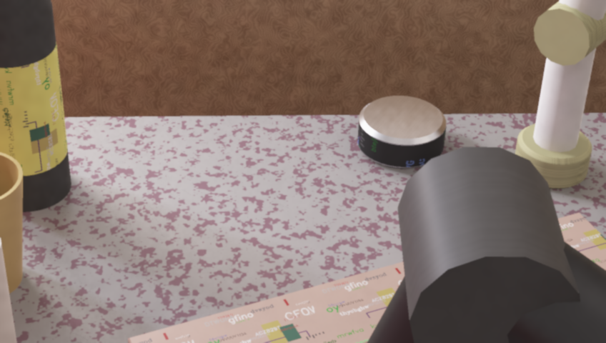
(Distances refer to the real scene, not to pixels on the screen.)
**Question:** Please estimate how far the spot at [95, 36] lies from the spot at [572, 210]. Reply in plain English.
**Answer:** Estimated: 571 mm.

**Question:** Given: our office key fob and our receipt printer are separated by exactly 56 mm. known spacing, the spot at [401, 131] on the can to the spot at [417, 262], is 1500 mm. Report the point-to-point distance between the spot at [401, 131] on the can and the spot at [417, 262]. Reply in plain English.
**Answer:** The stated value is 1500 mm.

